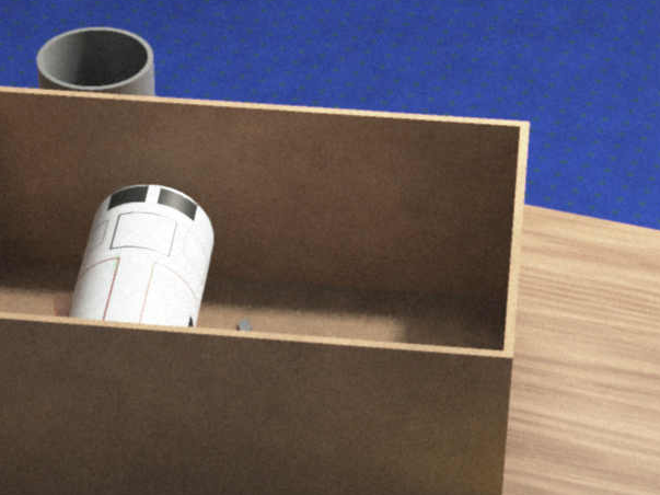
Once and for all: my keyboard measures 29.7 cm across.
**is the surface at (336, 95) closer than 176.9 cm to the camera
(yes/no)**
No.

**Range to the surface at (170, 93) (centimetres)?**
276.2 cm or so.

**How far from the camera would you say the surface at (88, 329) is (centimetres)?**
That's 111.8 cm.

